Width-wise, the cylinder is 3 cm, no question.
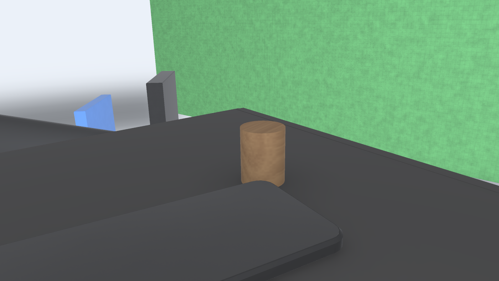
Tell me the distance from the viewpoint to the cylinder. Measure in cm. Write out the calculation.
Actual span ≈ 3.0 cm (from the question)
Edge pixels: (240, 153), (284, 153)
Span in the image = 284 − 240 = 44 px
Focal length ≈ 380 px
Depth = focal length × actual span ÷ span in the image = 380 × 3.0 ÷ 44 = 25.9 cm
